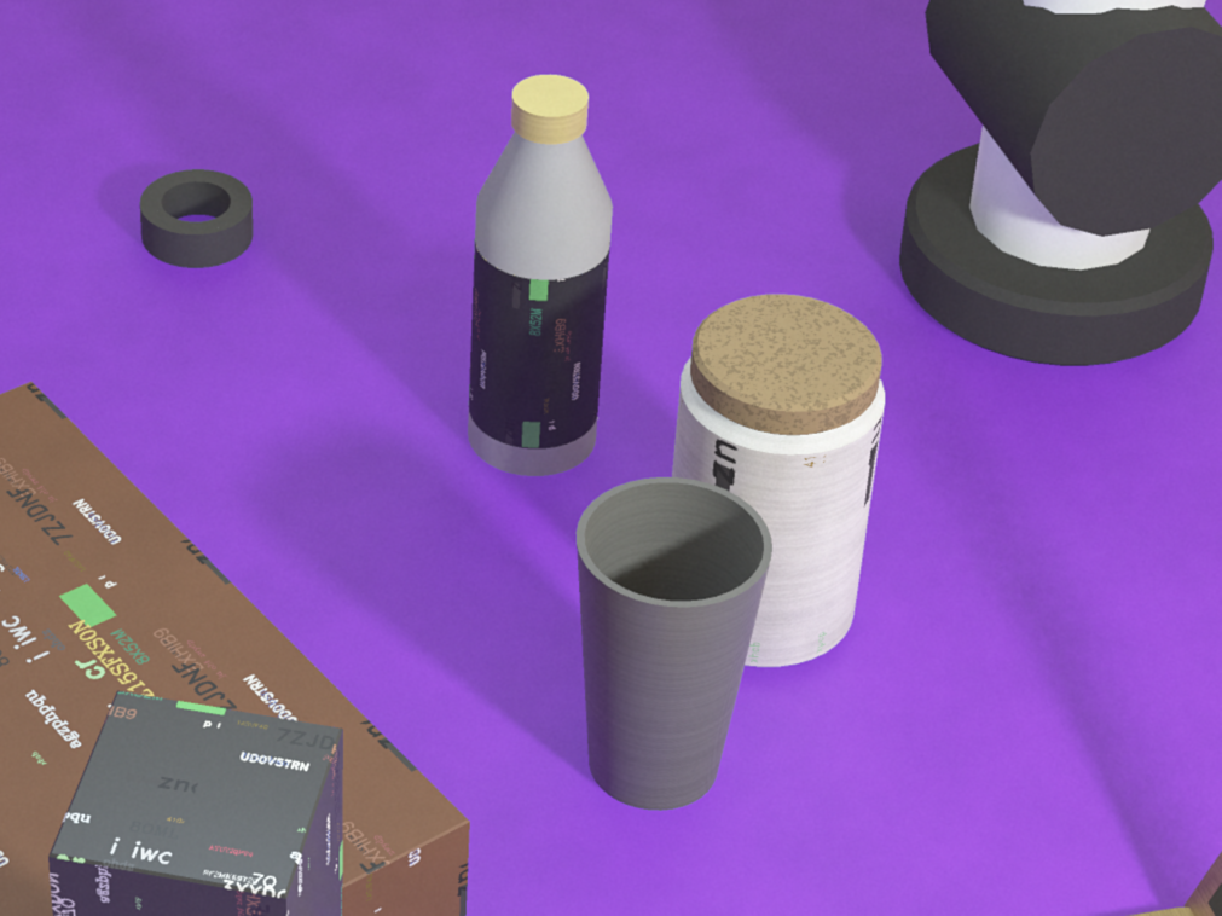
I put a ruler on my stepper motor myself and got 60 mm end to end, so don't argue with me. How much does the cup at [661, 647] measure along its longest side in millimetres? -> 126
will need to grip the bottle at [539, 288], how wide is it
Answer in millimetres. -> 54
